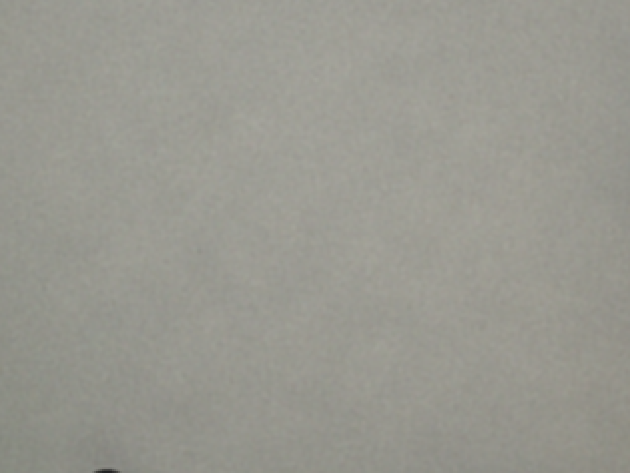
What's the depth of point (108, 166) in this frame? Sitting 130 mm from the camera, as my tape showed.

130 mm.

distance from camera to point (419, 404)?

133 mm.

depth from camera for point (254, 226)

130 mm.

